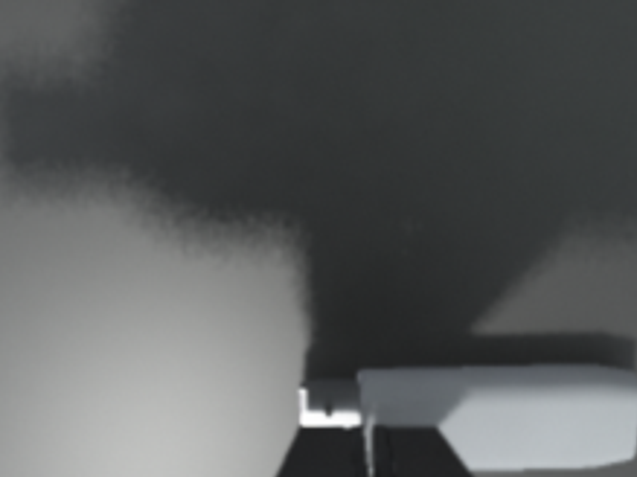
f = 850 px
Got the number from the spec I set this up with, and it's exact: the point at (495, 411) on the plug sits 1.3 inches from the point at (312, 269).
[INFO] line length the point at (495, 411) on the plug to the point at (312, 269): 1.3 inches
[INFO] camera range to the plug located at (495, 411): 4.8 inches
